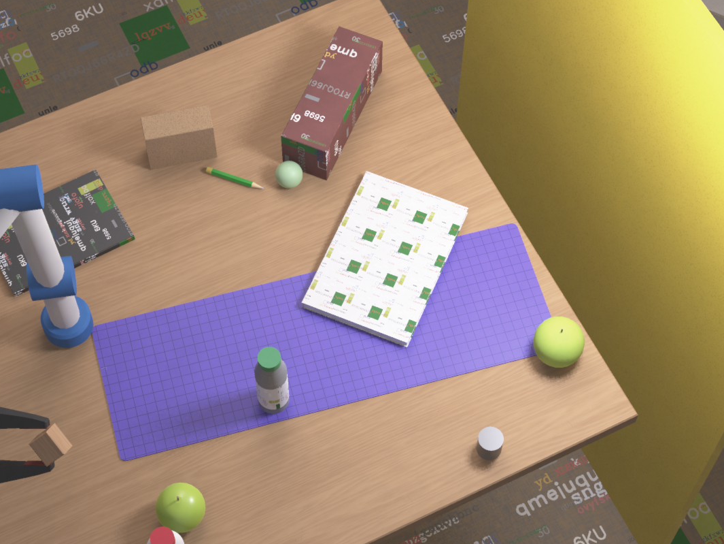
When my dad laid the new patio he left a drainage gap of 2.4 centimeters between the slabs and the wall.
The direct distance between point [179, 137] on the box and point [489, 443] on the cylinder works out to 63 centimeters.
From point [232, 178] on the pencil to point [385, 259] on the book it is 26 centimeters.
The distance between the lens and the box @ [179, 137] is 228 centimeters.
